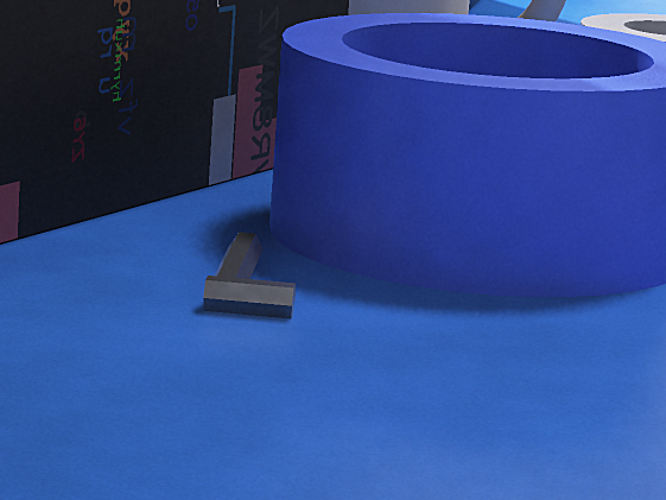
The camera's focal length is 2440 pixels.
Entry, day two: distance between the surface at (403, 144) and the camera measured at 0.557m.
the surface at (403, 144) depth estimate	0.557m
